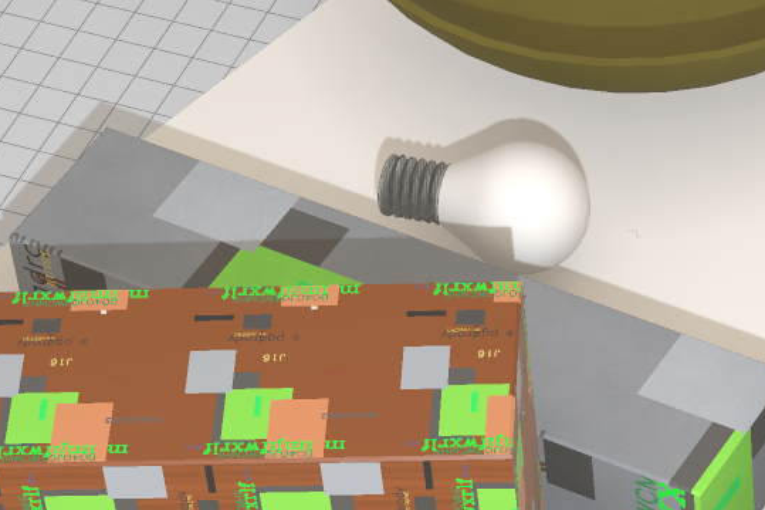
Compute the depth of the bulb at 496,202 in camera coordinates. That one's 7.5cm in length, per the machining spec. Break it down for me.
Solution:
Real span ≈ 7.5 cm, as given
Endpoints: (379, 207), (589, 207)
Apparent span = 589 - 379 = 210 px
Focal length ≈ 4580 px
Depth = focal length * real span / apparent span = 4580 * 7.5 / 210 = 163.6 cm
